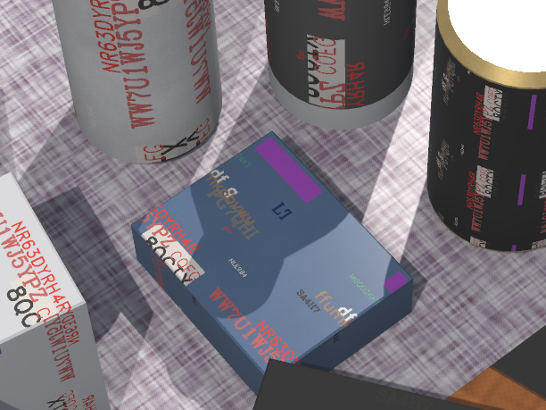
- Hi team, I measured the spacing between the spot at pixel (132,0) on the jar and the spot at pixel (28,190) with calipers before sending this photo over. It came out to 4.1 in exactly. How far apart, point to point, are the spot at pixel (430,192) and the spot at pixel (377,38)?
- 2.2 in.
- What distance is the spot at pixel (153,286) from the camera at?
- 26 in.
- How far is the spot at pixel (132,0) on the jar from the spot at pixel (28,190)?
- 4.1 in.
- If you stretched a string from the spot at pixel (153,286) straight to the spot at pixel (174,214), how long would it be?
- 1.1 in.
